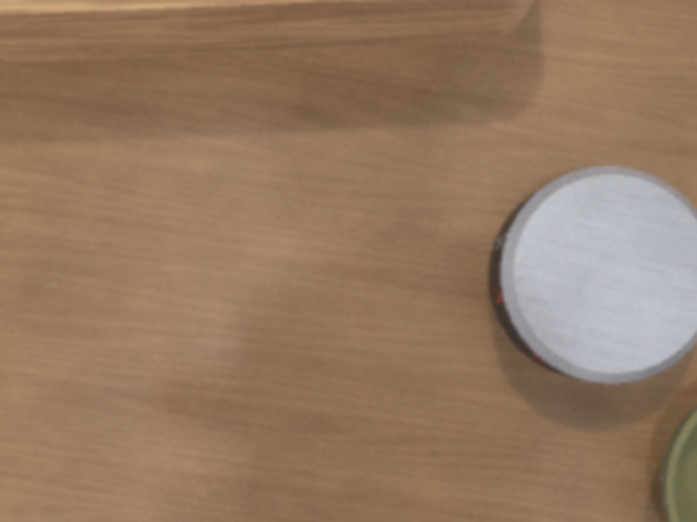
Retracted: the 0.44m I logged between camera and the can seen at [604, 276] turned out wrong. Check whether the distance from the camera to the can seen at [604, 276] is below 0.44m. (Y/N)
Y

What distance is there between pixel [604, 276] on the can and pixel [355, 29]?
Approximately 0.14m.

